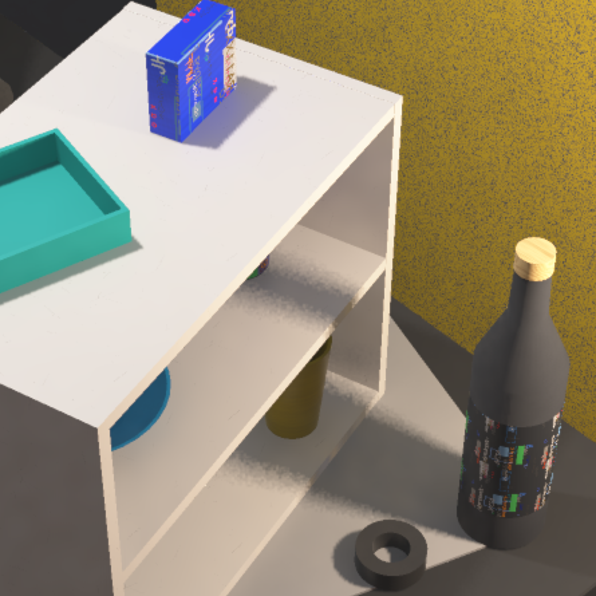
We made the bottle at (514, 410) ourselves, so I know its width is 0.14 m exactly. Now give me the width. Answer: 0.14 m
